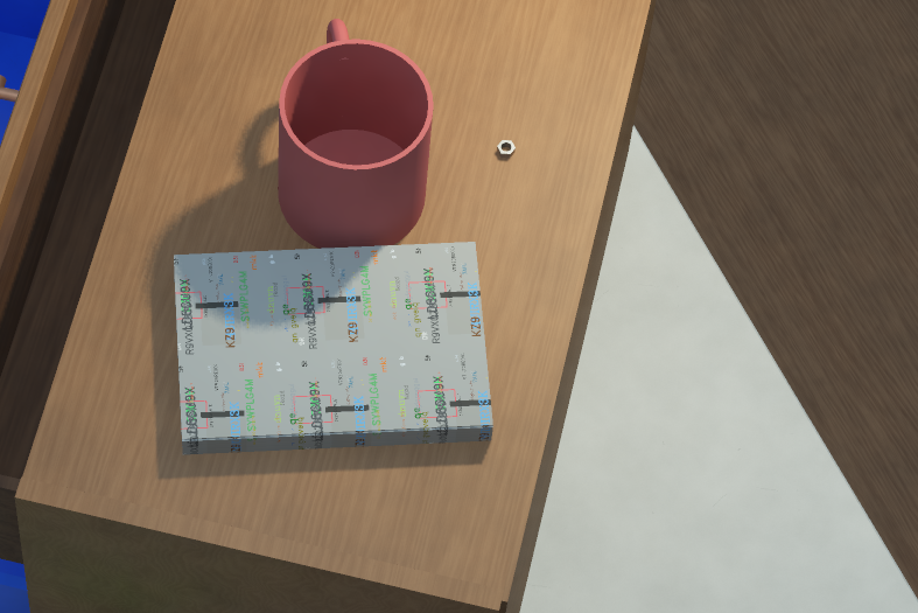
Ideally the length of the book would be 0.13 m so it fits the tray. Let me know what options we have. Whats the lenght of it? about 0.18 m
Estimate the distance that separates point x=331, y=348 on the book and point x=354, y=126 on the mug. about 0.16 m
